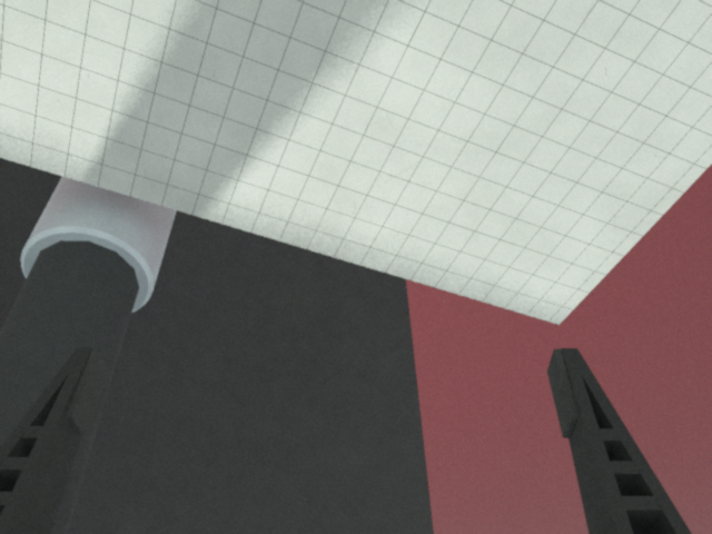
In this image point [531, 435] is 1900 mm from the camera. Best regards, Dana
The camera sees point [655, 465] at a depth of 2033 mm.
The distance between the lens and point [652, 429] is 1893 mm.
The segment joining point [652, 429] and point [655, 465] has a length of 217 mm.
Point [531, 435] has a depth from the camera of 1900 mm.
